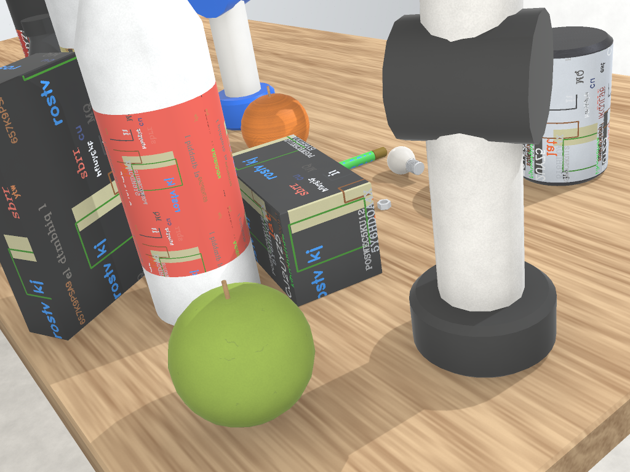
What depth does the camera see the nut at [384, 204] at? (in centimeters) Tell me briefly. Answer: Somewhere near 58.1 cm.
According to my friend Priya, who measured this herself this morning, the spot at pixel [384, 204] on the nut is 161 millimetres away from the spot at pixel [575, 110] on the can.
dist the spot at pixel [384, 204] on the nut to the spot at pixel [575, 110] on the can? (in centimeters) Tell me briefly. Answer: According to the information above, 16.1 cm.
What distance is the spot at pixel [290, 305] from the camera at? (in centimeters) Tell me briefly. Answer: It's 37.4 cm away.
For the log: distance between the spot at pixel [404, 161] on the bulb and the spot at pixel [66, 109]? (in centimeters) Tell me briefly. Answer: I get 28.5 cm.
